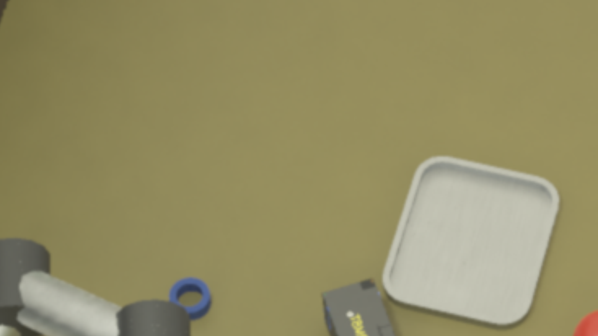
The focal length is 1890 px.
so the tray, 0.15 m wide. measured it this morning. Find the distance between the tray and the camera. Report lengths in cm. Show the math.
Actual span ≈ 15.0 cm (from the question)
Opposite edges: (400, 222), (541, 262)
Span in pixels = √((541 - 400)² + (262 - 222)²) = 147 px
Depth = focal length × actual span / span in pixels = 1890 × 15.0 / 147 = 192.9 cm
